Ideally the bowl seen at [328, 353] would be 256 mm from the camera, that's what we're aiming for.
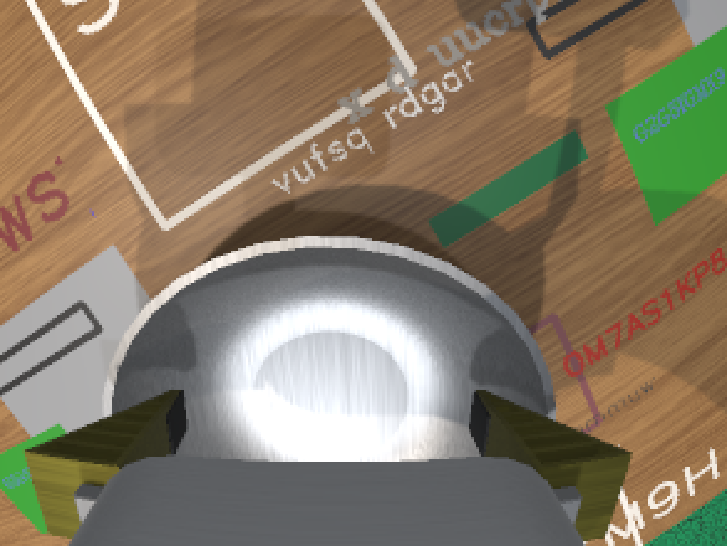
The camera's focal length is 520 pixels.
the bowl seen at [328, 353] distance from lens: 190 mm
